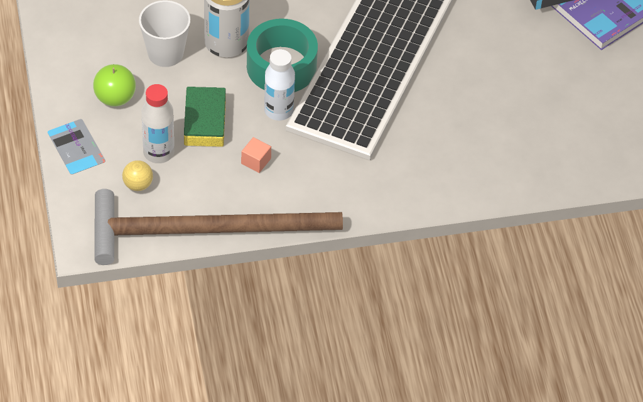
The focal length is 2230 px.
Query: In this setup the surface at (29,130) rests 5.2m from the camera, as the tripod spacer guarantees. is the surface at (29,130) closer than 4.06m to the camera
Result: Nope.
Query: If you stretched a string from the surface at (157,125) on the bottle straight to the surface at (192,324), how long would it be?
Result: I get 1.22m.
